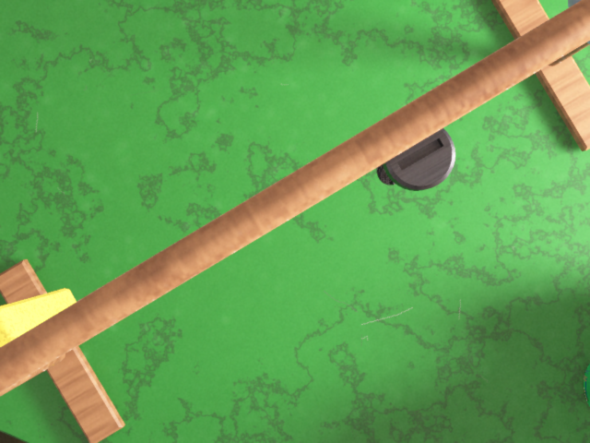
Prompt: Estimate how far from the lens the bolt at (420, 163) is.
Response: about 313 mm

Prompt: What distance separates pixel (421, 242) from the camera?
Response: about 612 mm

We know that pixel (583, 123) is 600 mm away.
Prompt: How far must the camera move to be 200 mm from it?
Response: 400 mm

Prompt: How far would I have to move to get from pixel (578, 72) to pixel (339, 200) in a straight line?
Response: about 222 mm

